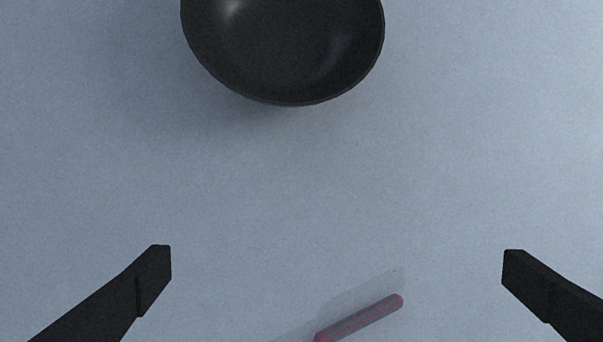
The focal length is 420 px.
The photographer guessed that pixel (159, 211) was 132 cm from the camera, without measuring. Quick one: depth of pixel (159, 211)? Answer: 34 cm
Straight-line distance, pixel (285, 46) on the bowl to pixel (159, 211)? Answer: 19 cm
